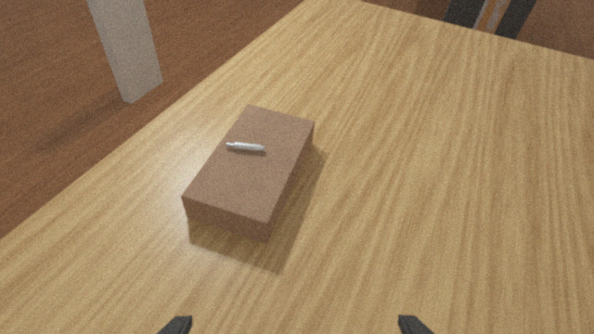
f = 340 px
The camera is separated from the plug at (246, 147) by 16.7 inches.
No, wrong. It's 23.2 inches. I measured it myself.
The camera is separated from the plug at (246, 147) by 23.2 inches.
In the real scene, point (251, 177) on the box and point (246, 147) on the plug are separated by 2.4 inches, point to point.
